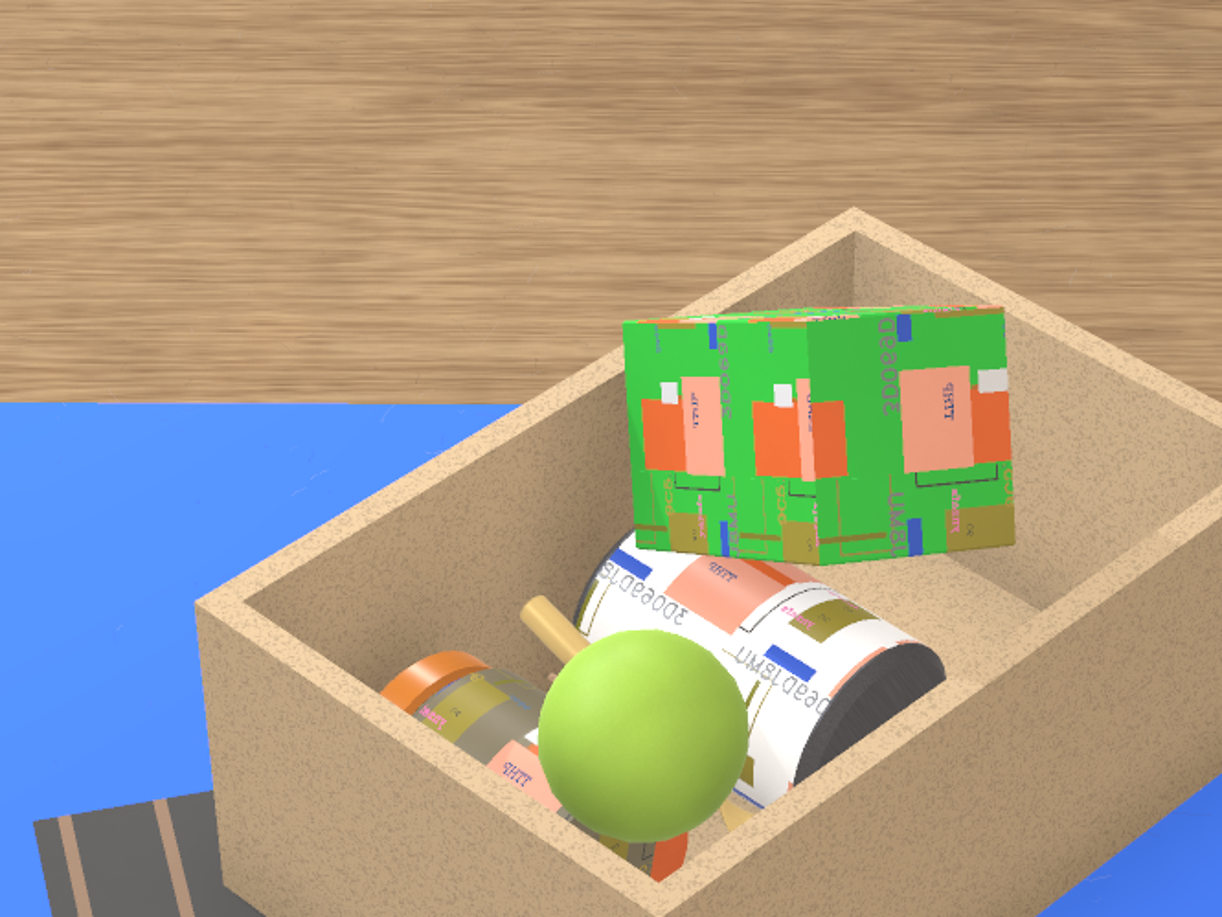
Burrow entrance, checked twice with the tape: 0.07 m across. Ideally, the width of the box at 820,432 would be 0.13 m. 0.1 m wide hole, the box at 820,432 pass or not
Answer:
Yes.
